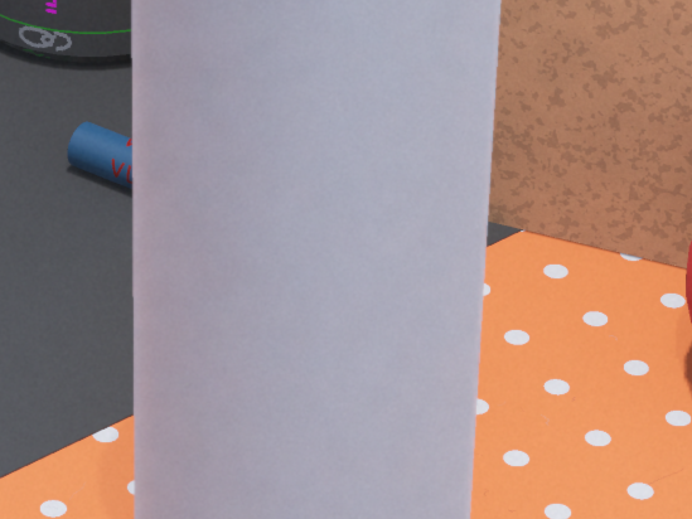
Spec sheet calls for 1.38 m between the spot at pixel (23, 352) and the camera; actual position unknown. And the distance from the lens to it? 1.22 m or so.
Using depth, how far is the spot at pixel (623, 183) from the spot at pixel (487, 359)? About 0.07 m.
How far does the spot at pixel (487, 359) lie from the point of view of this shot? Somewhere near 1.22 m.
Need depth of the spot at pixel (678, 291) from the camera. I'd estimate 1.26 m.
